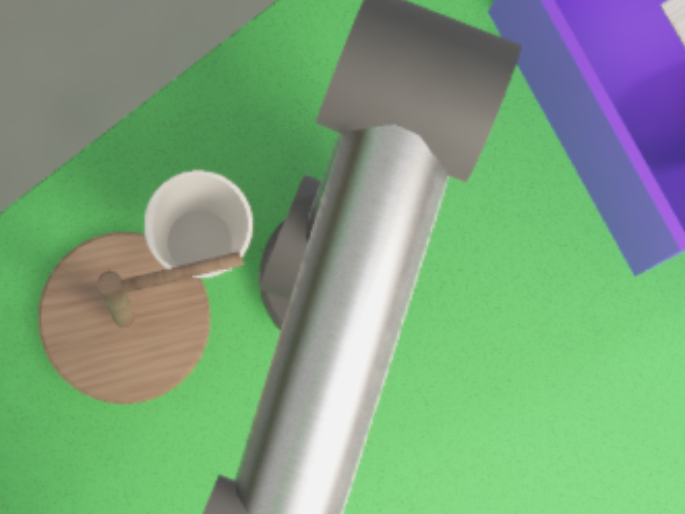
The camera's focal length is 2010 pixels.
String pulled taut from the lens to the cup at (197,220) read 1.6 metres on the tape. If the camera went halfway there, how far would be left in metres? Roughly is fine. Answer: 0.8
